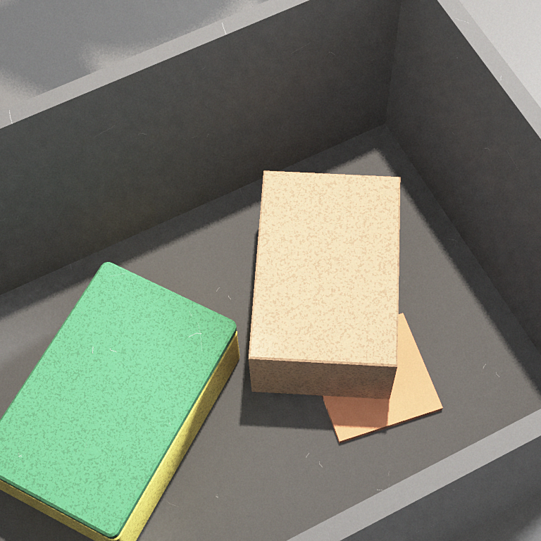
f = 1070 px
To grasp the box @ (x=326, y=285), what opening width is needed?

around 6 cm

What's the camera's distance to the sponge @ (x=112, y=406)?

around 43.7 cm

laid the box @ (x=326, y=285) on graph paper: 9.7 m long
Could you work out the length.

About 9.7 cm, going by the photo. Is 9.7 m a typo?

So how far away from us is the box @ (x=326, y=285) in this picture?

around 45.1 cm

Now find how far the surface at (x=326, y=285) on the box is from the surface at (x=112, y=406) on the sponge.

around 10.2 cm

